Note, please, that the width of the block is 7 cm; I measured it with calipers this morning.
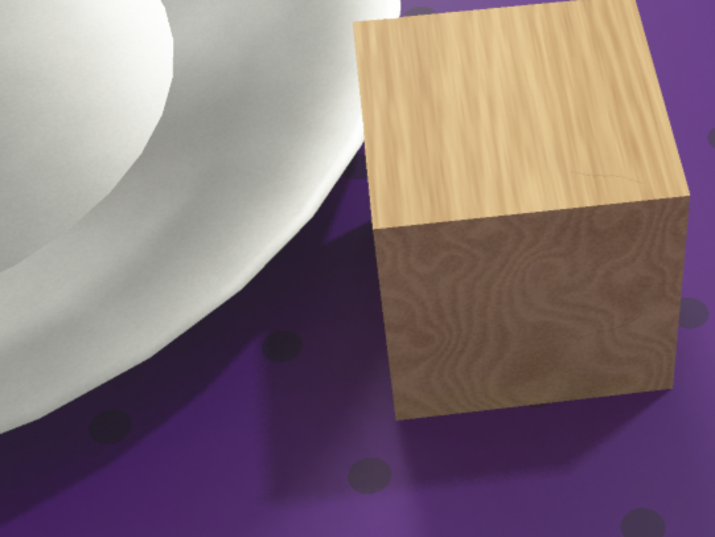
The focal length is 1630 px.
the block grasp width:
7 cm
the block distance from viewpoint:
36 cm
